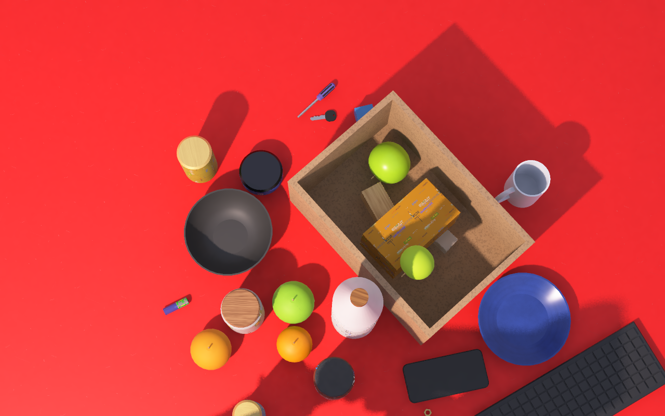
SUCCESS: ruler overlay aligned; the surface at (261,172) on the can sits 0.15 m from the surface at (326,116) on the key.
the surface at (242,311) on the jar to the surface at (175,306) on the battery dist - 0.14 m.
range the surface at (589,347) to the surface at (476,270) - 0.22 m.
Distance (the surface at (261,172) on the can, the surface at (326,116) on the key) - 0.15 m.
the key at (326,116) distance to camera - 1.81 m.
